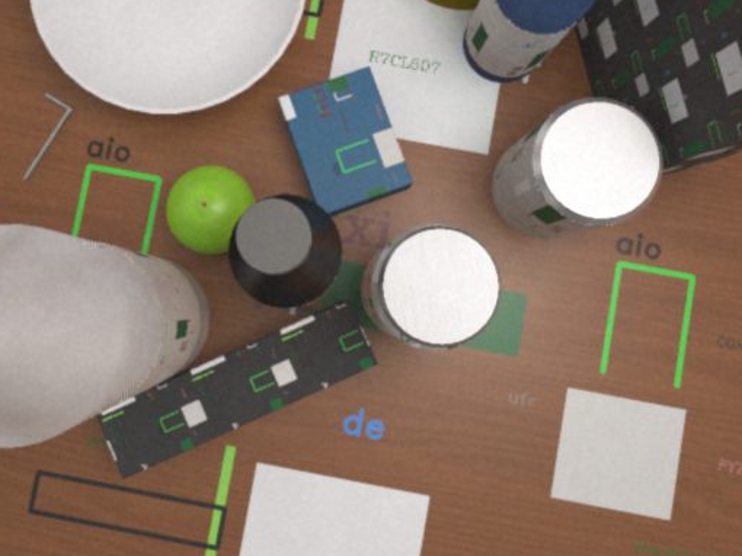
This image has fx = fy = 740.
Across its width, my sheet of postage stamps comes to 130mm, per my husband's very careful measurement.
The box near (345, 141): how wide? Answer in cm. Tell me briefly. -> I'd put it at 6.7 cm.
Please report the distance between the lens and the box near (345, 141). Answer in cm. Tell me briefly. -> The box near (345, 141) sits about 50.7 cm away.
